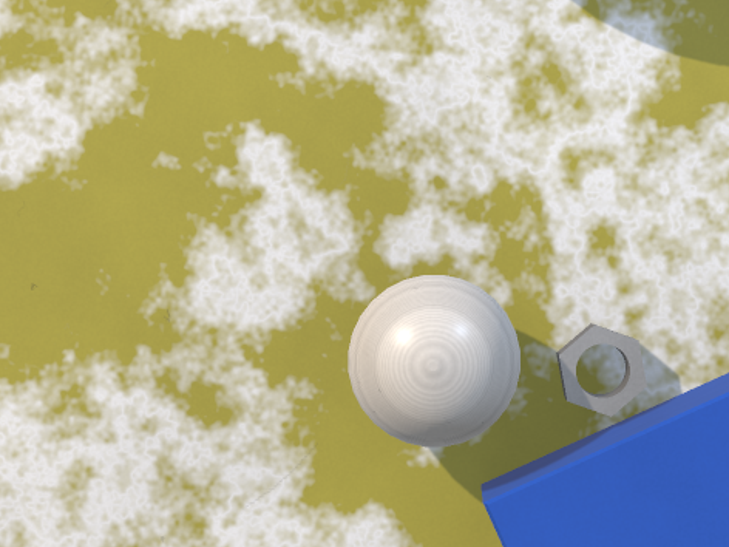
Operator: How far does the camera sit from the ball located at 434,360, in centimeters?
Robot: 35.3 cm.
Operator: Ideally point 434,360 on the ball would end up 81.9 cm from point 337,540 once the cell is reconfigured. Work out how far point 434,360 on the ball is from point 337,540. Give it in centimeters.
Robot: 6.6 cm.
